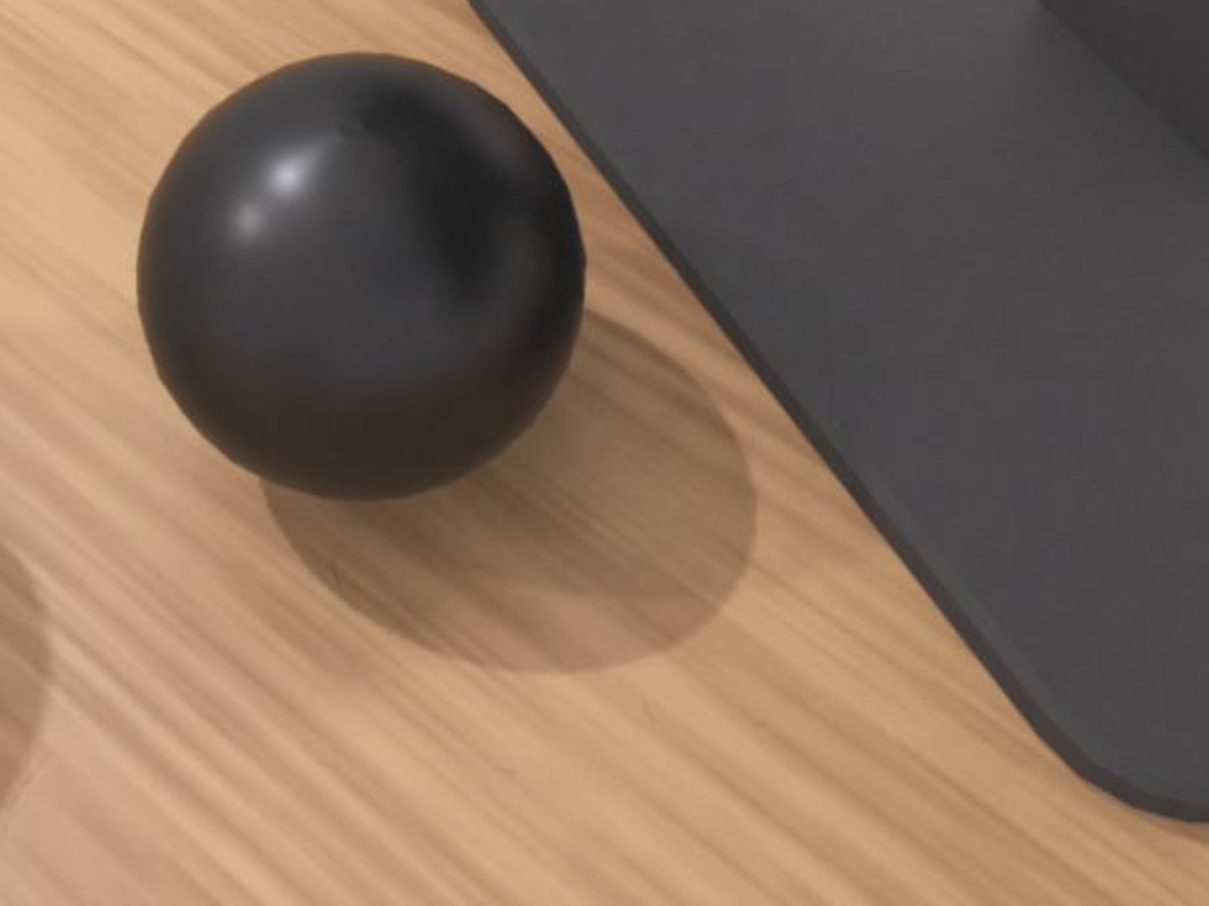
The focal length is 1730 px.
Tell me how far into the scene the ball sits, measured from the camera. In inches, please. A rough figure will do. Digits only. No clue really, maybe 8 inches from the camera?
9

